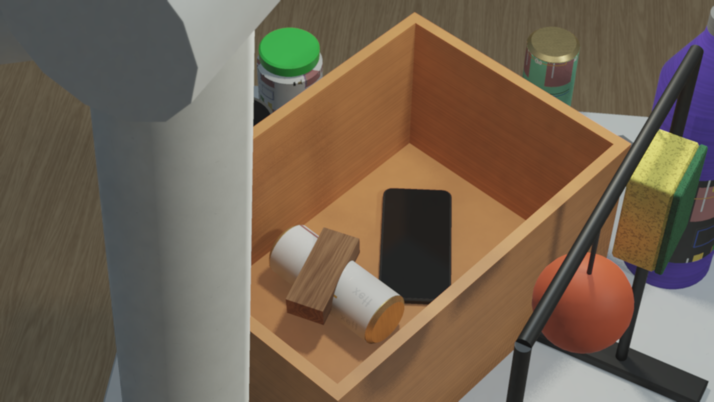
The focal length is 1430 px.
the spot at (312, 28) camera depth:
271.8 centimeters
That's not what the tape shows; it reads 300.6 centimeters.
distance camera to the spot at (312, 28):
300.6 centimeters
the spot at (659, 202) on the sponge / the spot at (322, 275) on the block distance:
46.8 centimeters
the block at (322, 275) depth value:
146.9 centimeters
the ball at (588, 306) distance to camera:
107.8 centimeters
